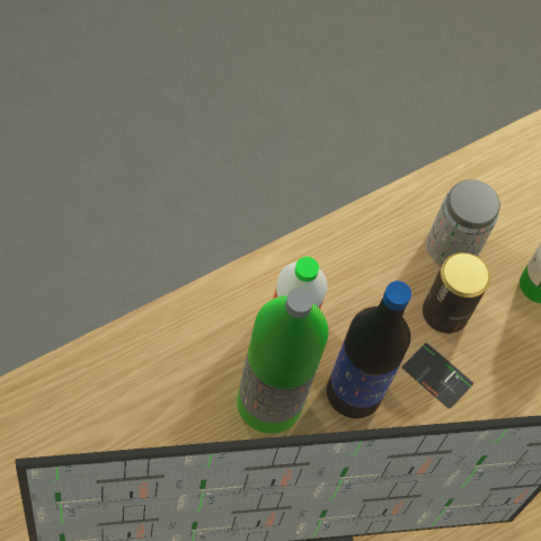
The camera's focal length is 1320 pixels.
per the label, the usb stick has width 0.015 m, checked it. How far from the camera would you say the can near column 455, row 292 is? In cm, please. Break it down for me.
Actual size ≈ 6.3 cm
Edges: (433, 282), (477, 304)
Size in pixels = √((477 - 433)² + (304 - 282)²) = 49 px
Depth = focal length · actual size / size in pixels = 1320 · 6.3 / 49 = 169.7 cm
